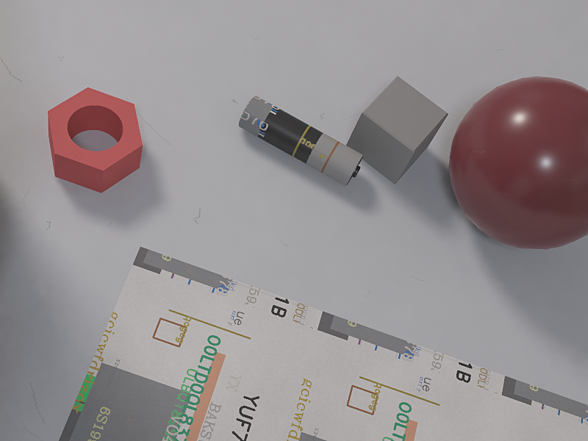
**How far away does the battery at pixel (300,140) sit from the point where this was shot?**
About 37.3cm.

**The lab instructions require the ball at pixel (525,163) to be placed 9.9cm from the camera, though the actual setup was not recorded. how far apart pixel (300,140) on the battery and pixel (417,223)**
About 5.8cm.

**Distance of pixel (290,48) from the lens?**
About 41cm.

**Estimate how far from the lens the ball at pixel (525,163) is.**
About 33.6cm.

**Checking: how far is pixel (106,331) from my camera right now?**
About 33.3cm.

